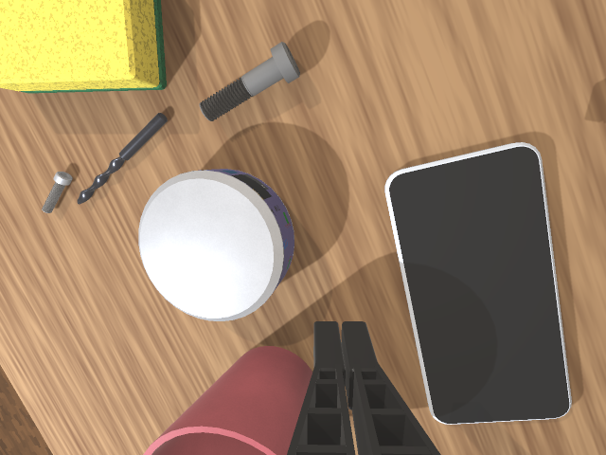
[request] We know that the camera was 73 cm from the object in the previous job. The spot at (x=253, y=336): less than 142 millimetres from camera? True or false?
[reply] false
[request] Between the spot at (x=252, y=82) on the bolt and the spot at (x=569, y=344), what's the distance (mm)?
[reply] 224 millimetres
